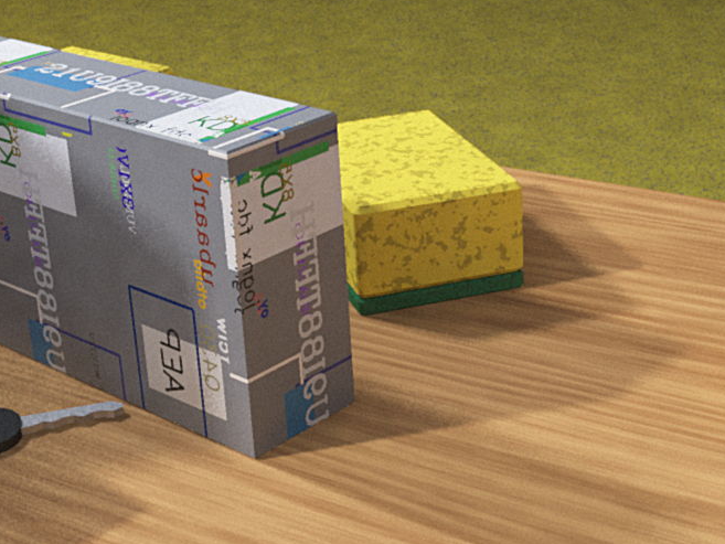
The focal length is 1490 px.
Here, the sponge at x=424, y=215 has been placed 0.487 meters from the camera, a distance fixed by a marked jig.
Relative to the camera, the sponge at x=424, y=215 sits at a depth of 0.487 meters.
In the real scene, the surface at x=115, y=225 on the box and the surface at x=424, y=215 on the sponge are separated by 0.111 meters, point to point.
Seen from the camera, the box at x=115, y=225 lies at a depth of 0.422 meters.
